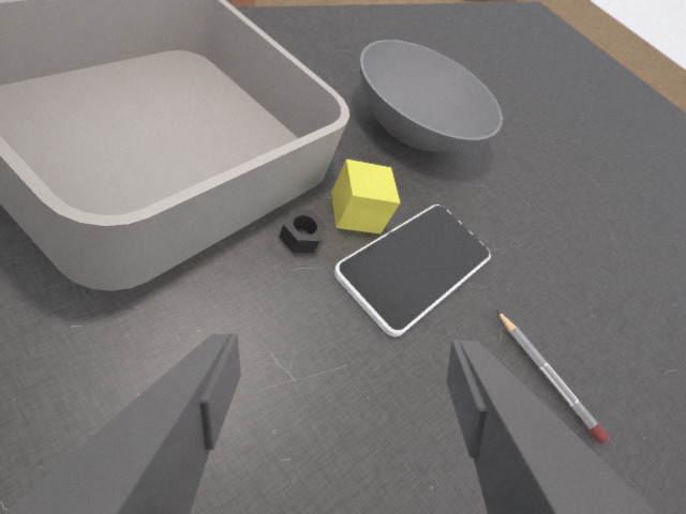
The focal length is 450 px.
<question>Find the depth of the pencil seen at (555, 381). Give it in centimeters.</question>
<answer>36.6</answer>
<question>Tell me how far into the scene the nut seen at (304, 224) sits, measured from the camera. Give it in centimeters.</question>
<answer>37.6</answer>
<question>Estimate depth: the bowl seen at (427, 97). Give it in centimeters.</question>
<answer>56.5</answer>
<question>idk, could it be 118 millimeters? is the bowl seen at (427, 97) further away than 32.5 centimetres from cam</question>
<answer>Yes.</answer>
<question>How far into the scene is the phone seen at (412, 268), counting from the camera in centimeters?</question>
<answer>38.6</answer>
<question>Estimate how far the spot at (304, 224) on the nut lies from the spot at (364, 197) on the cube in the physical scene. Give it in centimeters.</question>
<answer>5.5</answer>
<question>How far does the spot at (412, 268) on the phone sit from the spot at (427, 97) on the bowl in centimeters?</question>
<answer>28.1</answer>
